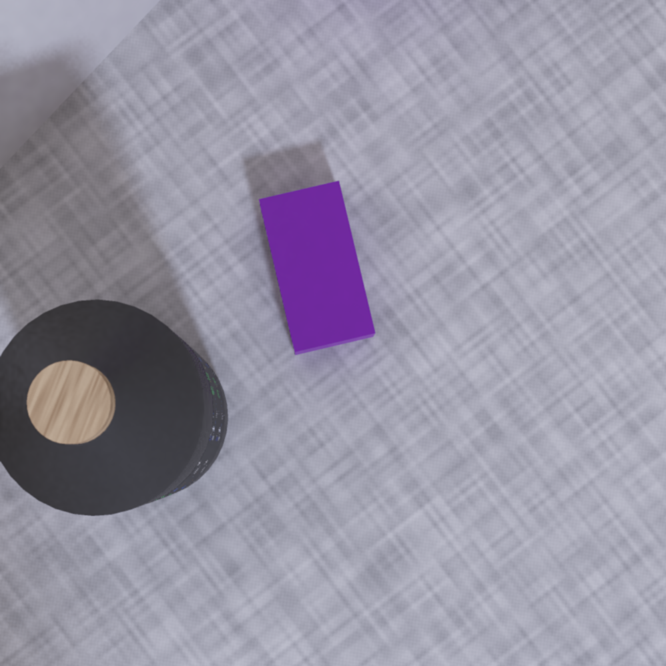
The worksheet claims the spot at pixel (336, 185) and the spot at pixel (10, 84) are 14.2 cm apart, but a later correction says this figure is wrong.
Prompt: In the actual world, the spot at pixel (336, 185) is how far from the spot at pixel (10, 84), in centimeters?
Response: 18.1 cm

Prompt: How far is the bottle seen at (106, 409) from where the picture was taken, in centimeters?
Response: 60.7 cm

